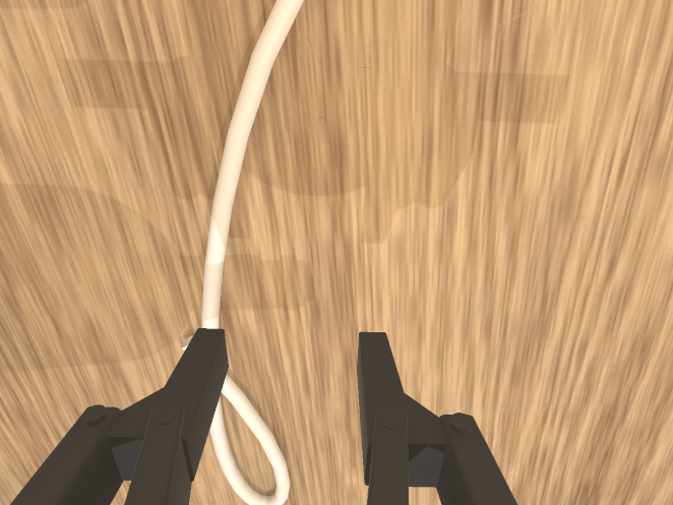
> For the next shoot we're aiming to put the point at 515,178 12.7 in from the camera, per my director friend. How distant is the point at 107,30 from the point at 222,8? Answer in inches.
1.4 in
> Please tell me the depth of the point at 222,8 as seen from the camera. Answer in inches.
4.7 in
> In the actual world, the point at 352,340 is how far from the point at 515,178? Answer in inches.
3.4 in
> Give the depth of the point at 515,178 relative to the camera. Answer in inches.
5.6 in
